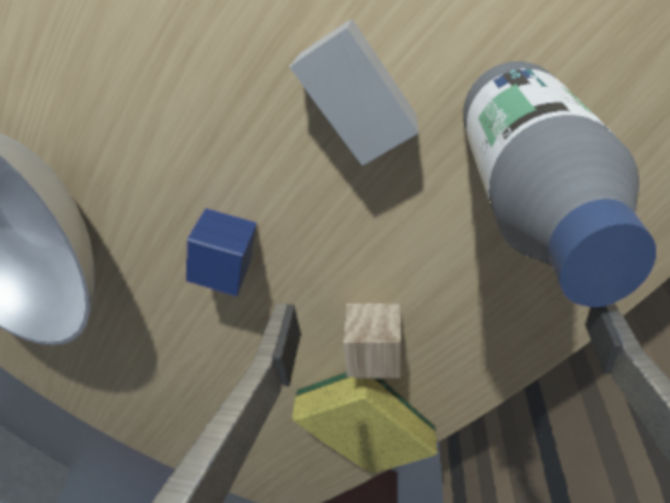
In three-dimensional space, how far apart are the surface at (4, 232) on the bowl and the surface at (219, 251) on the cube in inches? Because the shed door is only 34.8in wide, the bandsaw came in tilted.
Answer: 7.7
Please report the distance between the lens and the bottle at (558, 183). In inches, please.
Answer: 5
